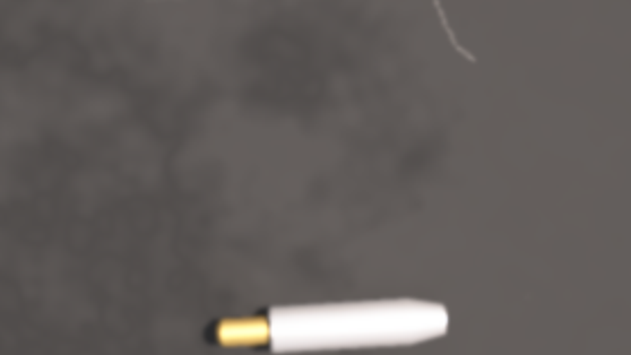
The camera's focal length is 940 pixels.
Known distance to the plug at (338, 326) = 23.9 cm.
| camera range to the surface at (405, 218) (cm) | 24.4 |
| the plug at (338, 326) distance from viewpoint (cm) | 23.9 |
